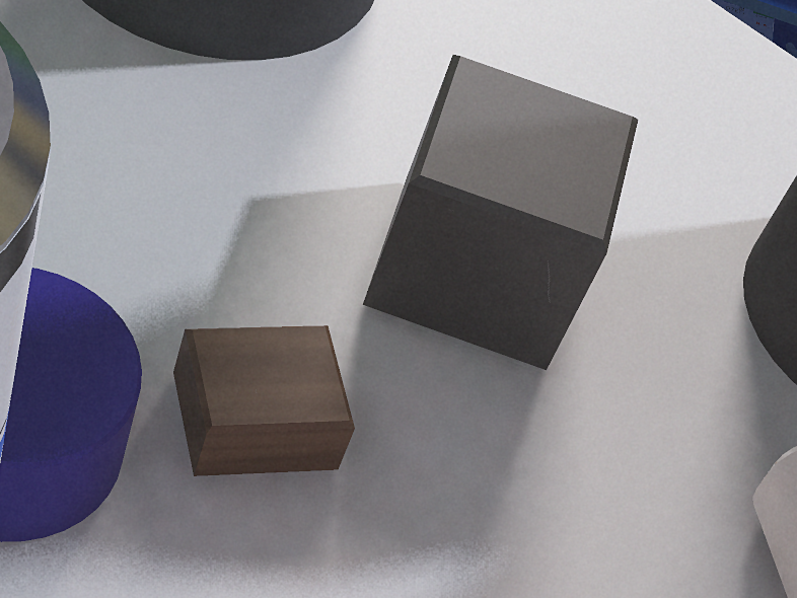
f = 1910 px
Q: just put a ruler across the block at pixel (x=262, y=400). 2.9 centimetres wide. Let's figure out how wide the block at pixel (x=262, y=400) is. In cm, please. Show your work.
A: Real span ≈ 2.9 cm, as given
There's nothing to calculate: the width is 2.9 cm.
